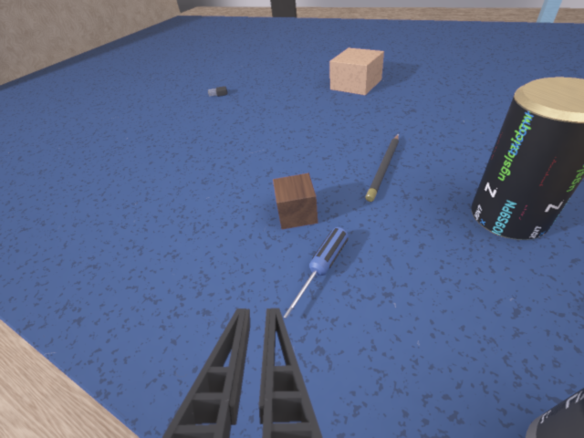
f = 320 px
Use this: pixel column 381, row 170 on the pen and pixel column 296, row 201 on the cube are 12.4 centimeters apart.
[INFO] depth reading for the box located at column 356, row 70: 51.1 centimeters
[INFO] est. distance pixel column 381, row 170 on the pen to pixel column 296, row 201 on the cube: 12.4 centimeters
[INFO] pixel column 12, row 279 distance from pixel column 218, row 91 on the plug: 42 centimeters
